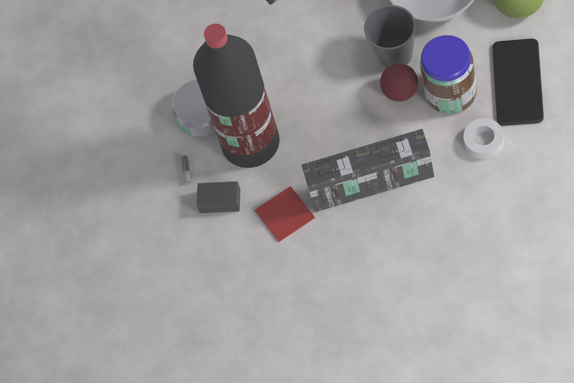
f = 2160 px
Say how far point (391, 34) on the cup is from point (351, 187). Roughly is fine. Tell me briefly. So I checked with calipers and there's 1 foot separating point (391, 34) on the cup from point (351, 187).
The answer is 1 foot.
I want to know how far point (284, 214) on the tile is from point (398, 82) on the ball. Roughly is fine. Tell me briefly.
1 foot
